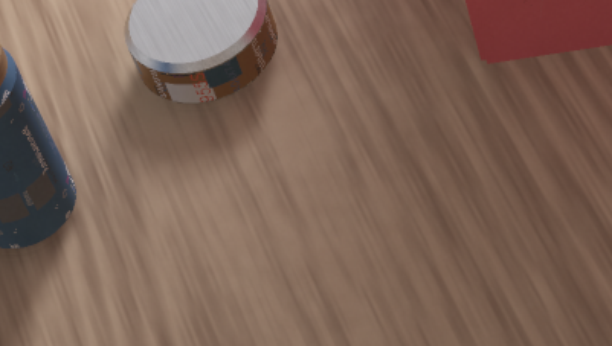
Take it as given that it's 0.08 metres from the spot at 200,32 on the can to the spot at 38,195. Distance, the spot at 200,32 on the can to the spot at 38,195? 0.08 metres
